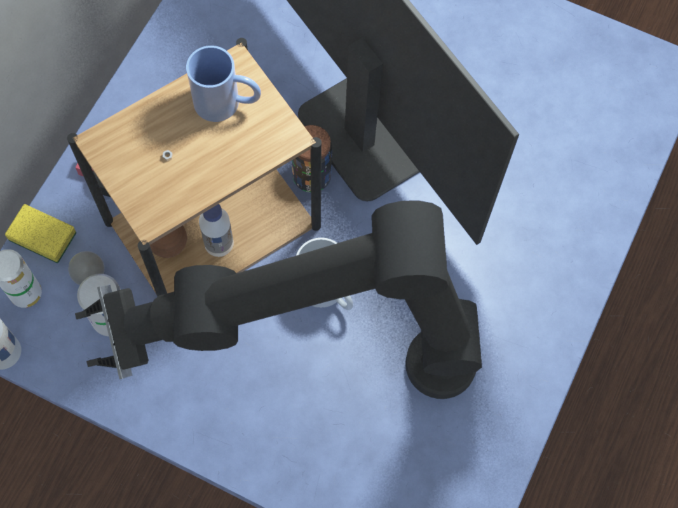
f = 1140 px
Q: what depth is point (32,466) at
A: 8.1 ft
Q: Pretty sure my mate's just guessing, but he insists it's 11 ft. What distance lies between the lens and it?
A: 8.1 ft
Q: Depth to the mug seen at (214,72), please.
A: 5.3 ft
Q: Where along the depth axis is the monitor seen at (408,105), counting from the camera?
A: 5.6 ft
